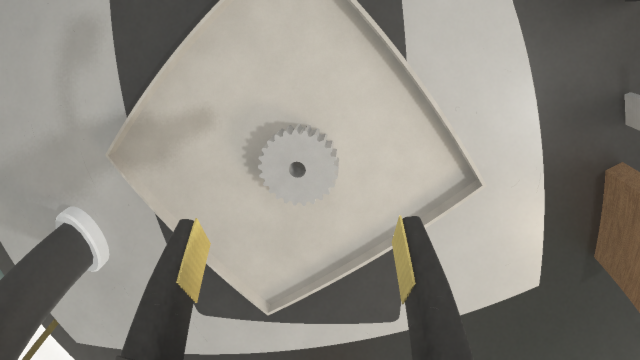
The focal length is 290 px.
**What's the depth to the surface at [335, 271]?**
26.2 cm

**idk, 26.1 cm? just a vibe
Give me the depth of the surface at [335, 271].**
26.2 cm

